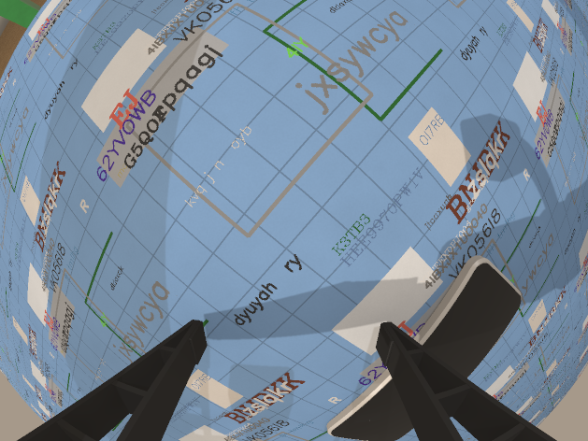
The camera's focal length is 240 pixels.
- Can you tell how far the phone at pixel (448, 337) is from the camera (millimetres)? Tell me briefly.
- Maybe 94 mm.
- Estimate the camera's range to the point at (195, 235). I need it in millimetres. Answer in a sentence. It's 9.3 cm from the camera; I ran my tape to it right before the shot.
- I'll go with the given 93 mm.
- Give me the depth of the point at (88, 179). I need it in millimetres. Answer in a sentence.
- That's 88 mm.
